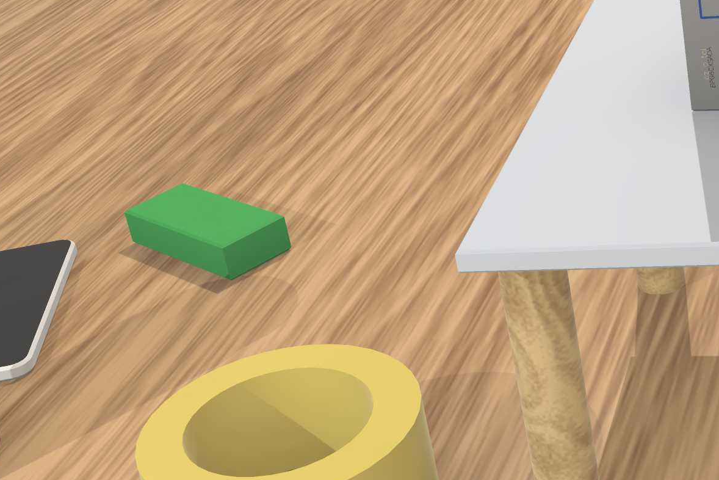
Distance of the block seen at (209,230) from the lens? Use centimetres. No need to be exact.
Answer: roughly 82 centimetres
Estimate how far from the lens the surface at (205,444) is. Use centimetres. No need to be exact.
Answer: roughly 60 centimetres
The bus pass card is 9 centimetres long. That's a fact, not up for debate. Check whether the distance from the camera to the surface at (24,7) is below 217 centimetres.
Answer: yes
